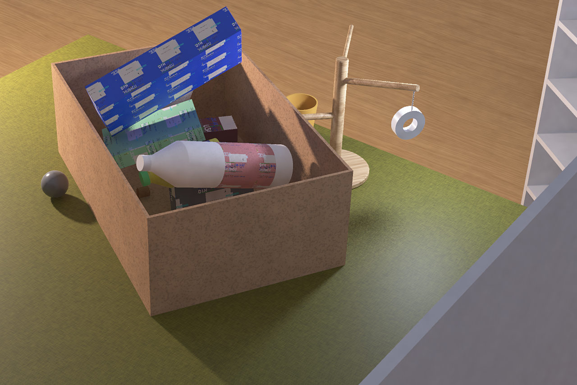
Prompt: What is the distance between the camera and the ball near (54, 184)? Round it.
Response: It's about 2.4 m away.

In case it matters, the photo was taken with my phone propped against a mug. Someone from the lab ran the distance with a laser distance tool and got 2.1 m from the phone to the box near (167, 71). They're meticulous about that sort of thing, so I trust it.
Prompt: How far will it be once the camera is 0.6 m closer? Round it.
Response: That comes to 1.5 m.

